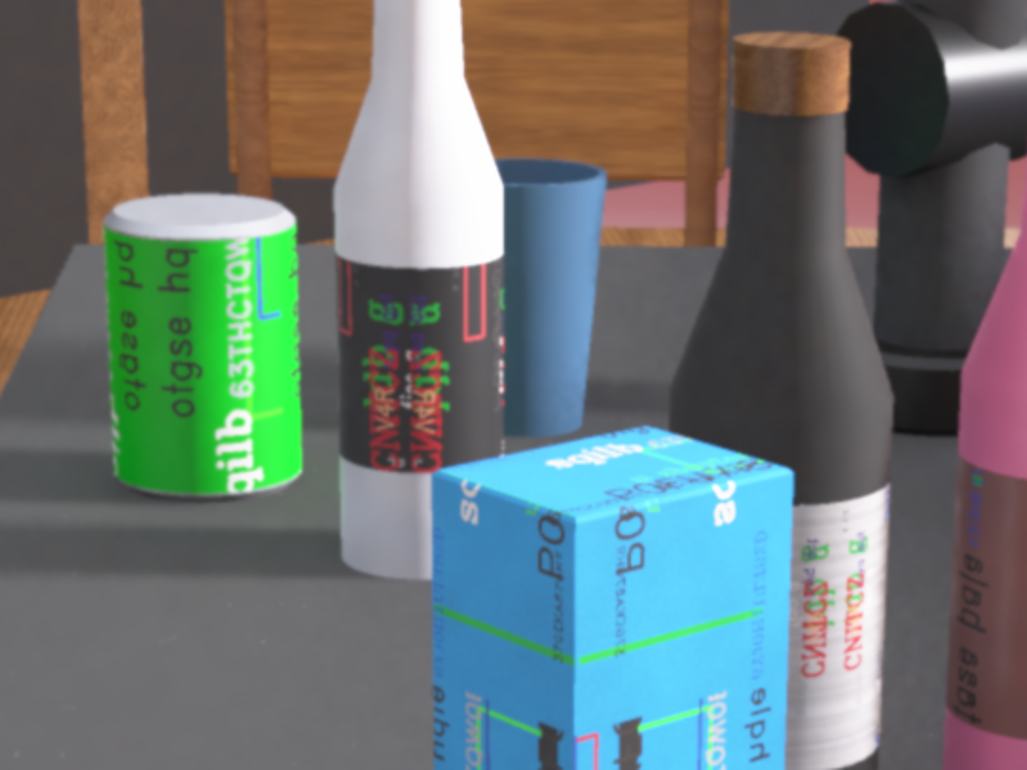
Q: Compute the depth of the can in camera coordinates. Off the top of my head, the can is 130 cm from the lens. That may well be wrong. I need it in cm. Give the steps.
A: Physical size ≈ 11.9 cm
Opposite edges: (198, 196), (208, 502)
Apparent size = √((208 - 198)² + (502 - 196)²) = 306 px
Focal length ≈ 2970 px
Distance from the camera = focal length · physical size / apparent size = 2970 · 11.9 / 306 = 115.5 cm
